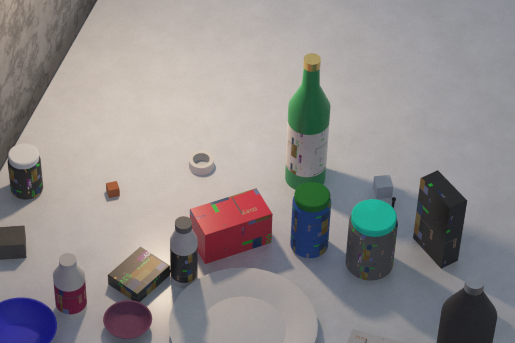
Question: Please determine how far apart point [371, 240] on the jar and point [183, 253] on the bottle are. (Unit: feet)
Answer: roughly 1.1 ft

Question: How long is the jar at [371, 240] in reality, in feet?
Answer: I make the jar at [371, 240] about 0.5 ft.

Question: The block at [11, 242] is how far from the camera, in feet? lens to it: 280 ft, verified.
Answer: I think there's been a mix-up: it looks like 10.3 ft, not 280 ft.

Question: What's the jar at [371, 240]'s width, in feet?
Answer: Roughly 0.3 ft.

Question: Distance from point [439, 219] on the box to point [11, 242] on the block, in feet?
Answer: Straight line: 2.5 ft.

